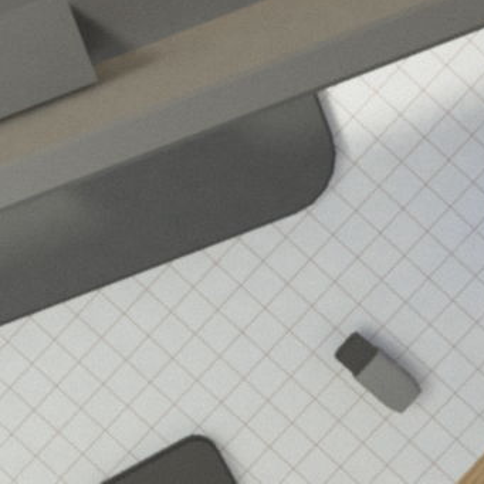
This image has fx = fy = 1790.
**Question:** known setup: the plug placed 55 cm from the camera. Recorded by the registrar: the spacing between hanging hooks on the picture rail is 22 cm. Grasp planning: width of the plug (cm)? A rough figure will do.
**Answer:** 1

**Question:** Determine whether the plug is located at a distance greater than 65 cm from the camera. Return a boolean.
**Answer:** false

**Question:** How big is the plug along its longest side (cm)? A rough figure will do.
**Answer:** 3

